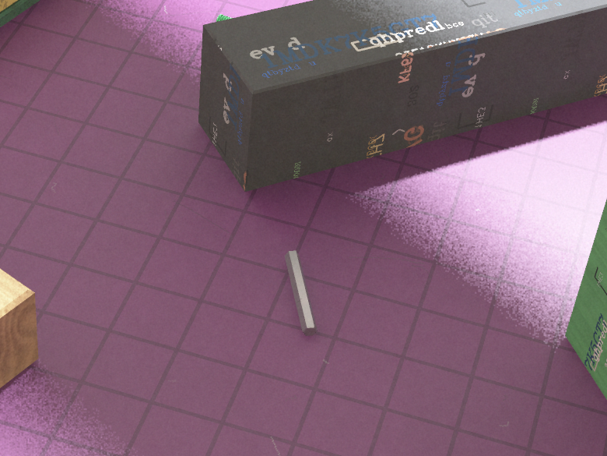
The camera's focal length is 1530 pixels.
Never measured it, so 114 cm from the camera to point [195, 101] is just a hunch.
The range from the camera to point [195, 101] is 58 cm.
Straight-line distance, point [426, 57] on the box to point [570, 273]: 9 cm.
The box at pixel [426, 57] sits 54 cm from the camera.
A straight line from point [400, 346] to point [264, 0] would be 19 cm long.
